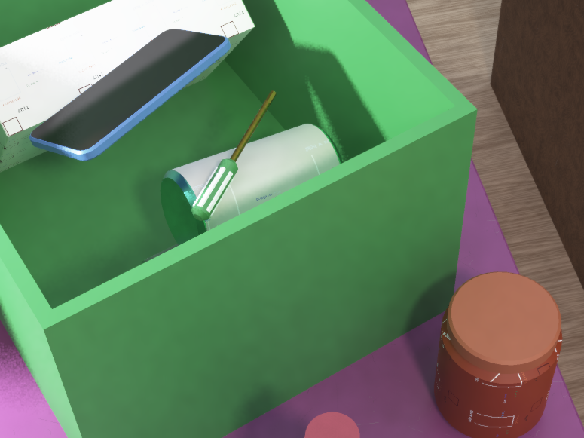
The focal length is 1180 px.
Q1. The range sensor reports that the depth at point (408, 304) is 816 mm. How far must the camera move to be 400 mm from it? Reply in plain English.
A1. It works out to 416 mm.

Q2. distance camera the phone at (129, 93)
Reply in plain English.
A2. Depth: 768 mm.

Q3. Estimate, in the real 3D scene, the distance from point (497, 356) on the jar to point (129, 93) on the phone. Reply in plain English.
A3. I get 288 mm.

